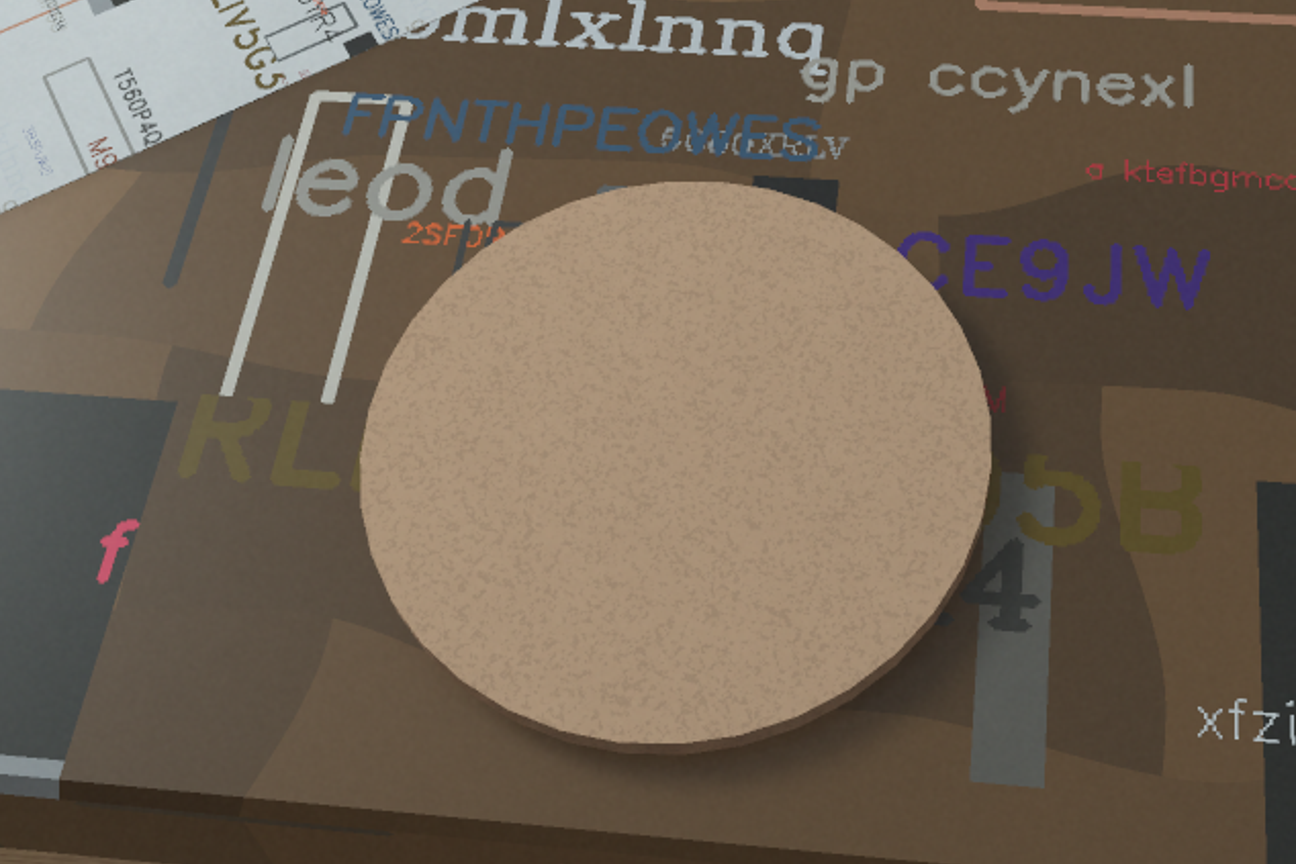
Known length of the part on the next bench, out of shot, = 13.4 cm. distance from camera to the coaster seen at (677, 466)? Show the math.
Physical size ≈ 8.8 cm
Edge pixels: (360, 468), (990, 468)
Size in pixels = 990 - 360 = 630 px
Focal length ≈ 2010 px
Depth = focal length × physical size / size in pixels = 2010 × 8.8 / 630 = 28.1 cm
